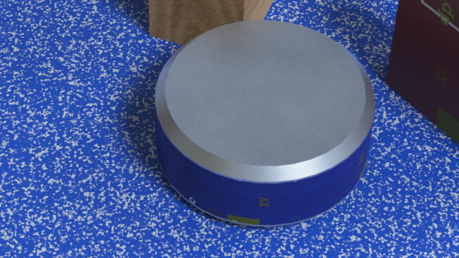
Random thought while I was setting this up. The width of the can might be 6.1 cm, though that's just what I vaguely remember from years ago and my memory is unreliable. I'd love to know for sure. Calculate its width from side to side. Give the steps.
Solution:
Distance ~ 48.5 cm
Opposite edges: (154, 107), (370, 138)
Apparent span = sqrt((370 - 154)**2 + (138 - 107)**2) = 218 px
Focal length ~ 1280 px
Real span = distance * apparent span / focal length = 48.5 * 218 / 1280 = 8.3 cm
